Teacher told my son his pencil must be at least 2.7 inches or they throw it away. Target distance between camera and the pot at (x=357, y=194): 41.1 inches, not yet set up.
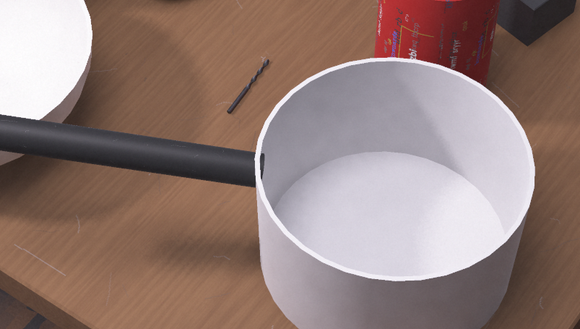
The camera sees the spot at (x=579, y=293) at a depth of 40.1 inches.
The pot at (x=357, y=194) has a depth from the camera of 41.7 inches.
